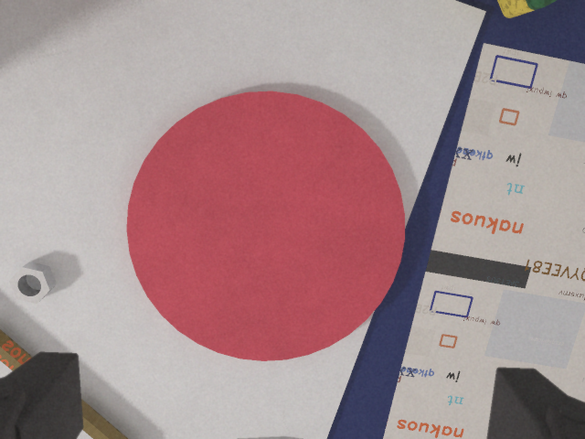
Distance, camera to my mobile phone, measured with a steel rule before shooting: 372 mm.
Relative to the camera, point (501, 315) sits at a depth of 214 mm.
